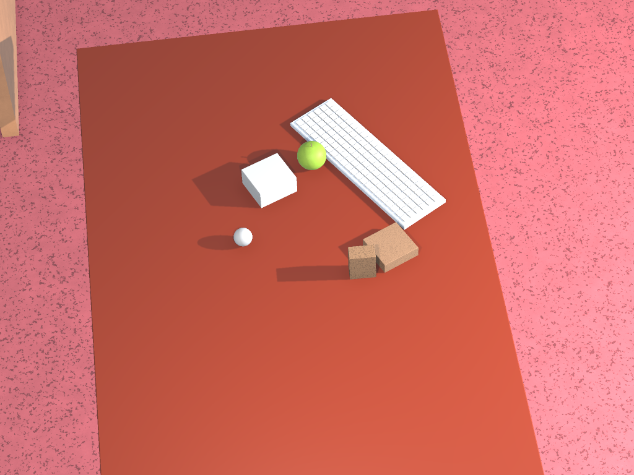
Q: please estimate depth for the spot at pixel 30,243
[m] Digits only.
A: 5.58
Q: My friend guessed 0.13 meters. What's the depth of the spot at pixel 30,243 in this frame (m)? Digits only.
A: 5.58
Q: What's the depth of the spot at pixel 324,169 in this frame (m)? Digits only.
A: 4.57
